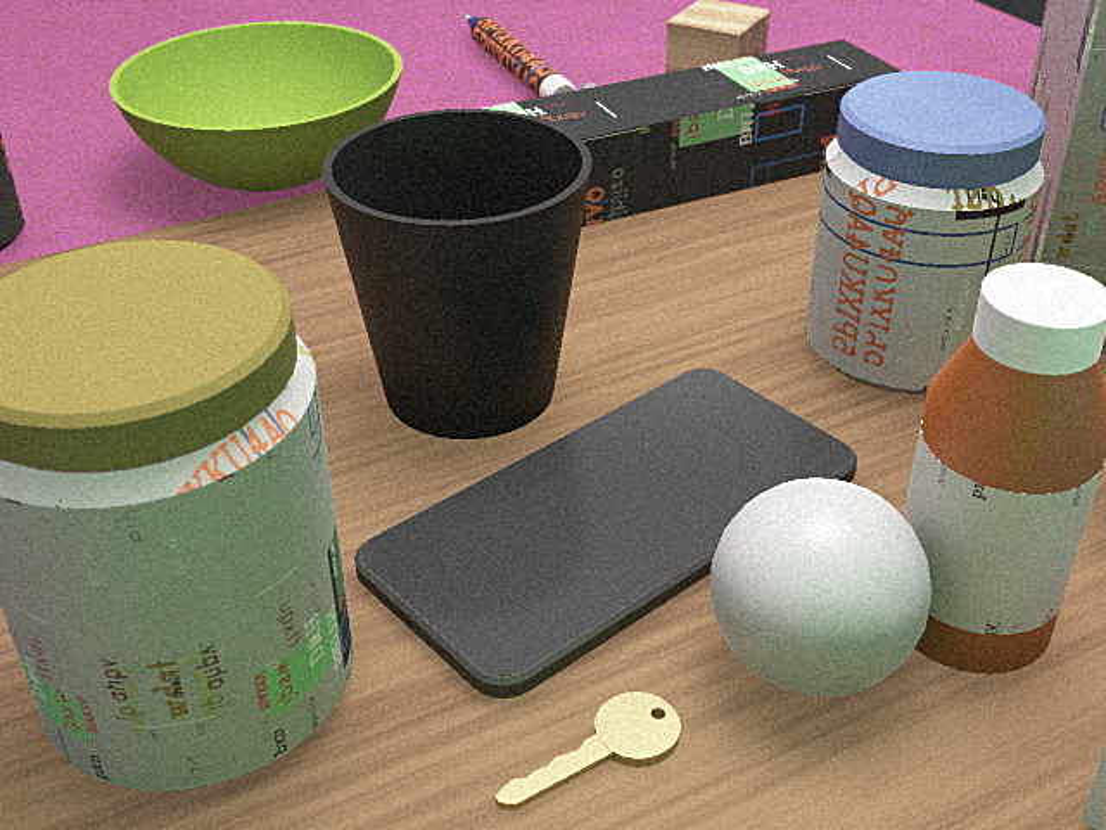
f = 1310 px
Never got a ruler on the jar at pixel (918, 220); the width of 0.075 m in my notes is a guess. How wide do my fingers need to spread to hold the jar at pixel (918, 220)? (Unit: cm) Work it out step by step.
Depth ≈ 44.2 cm
Endpoints: (819, 214), (1027, 249)
Size in the image = √((1027 − 819)² + (249 − 214)²) = 211 px
Physical size = depth × size in the image ÷ focal length = 44.2 × 211 ÷ 1310 = 7.1 cm
